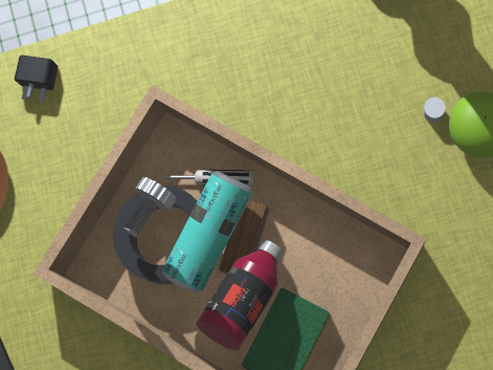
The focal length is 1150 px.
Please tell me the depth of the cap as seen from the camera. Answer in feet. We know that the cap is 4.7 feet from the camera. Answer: 4.7
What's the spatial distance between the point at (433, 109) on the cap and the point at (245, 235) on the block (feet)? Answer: 0.9
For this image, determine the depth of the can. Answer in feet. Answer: 4.3
